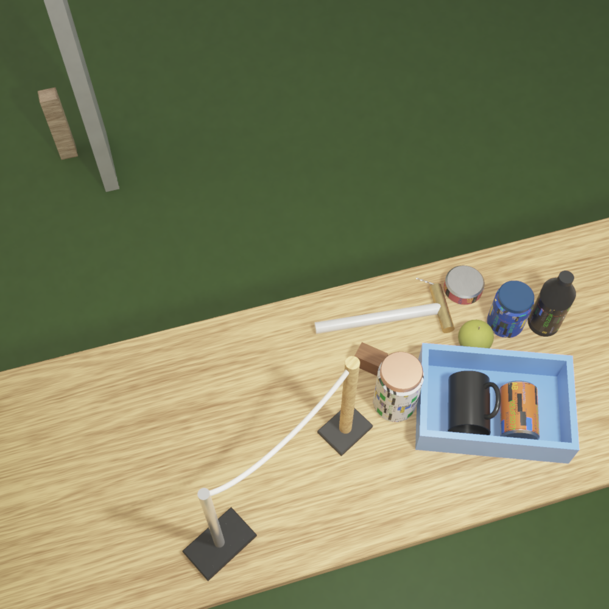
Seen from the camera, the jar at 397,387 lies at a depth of 1.58m.
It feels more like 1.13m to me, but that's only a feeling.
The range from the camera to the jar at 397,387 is 1.58m.
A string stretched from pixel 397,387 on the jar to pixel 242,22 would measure 2.35m.
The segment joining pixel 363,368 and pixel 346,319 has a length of 0.11m.
